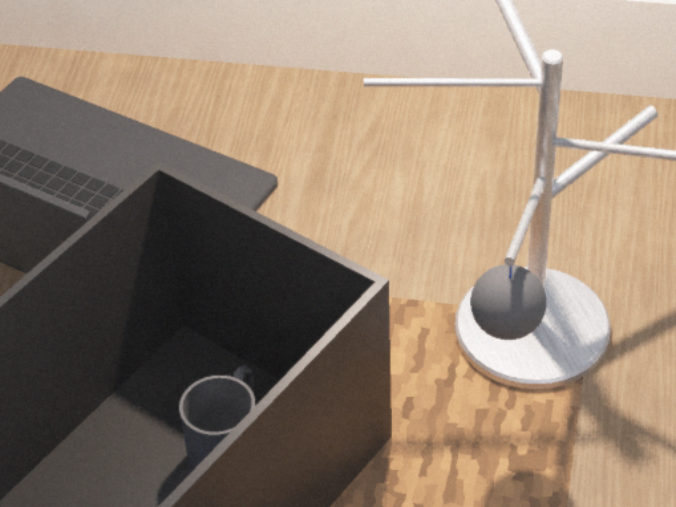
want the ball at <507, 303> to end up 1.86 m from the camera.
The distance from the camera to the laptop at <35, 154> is 1.87 m.
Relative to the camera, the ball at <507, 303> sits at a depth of 1.44 m.
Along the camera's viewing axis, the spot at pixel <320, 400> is 1.43 m out.
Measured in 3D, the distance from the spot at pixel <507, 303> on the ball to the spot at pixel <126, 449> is 0.41 m.
